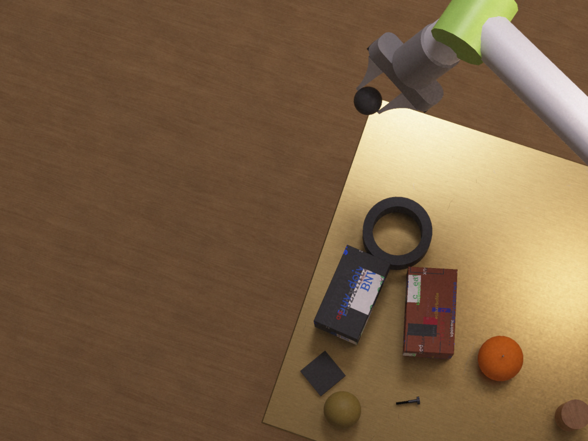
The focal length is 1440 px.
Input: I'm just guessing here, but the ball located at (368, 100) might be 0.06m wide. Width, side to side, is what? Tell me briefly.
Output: My estimate is 0.04m.
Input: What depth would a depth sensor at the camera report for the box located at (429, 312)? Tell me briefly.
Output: 2.15m or so.
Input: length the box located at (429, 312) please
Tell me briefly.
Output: I make the box located at (429, 312) about 0.13m.
